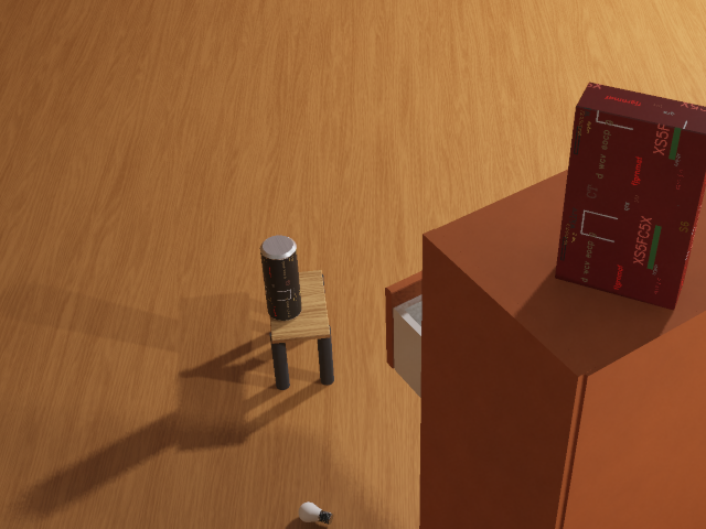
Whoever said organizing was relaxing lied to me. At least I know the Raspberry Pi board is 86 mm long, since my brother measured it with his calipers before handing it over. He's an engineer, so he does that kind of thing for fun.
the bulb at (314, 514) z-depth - 1515 mm
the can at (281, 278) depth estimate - 1602 mm
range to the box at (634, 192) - 820 mm
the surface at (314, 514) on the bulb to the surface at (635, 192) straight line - 847 mm
